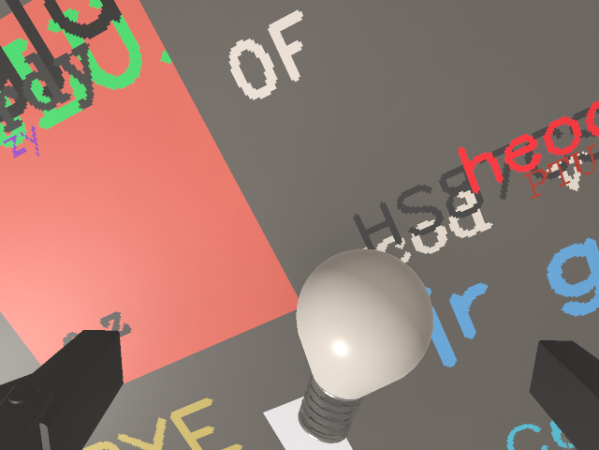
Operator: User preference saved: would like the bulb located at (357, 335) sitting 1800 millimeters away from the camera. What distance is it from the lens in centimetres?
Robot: Around 9.1 centimetres.
